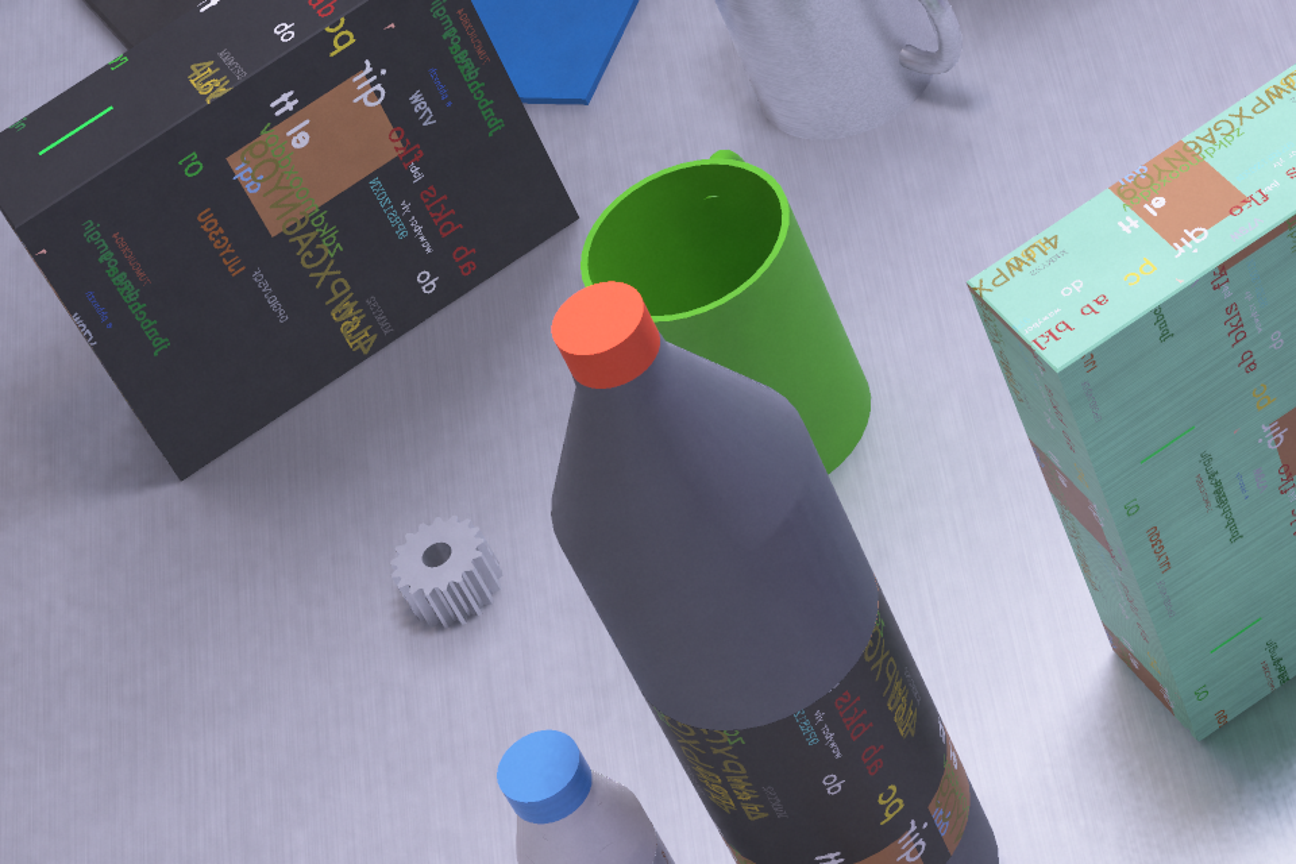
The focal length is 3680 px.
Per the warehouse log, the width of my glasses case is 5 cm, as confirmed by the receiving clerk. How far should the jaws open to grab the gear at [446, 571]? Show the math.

Distance ≈ 149.2 cm
Edges: (404, 597), (489, 546)
Apparent size = sqrt((489 - 404)^2 + (597 - 546)^2) = 99 px
Real size = distance * apparent size / focal length = 149.2 * 99 / 3680 = 4.0 cm
